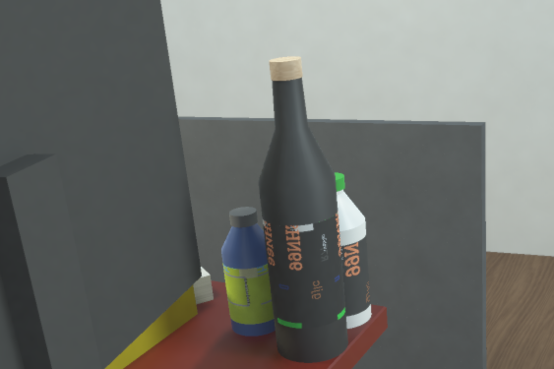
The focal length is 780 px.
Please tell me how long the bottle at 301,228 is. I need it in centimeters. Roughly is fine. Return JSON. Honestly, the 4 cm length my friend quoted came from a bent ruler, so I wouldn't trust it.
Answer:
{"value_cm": 30}
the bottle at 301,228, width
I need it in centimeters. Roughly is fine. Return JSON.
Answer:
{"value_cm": 7}
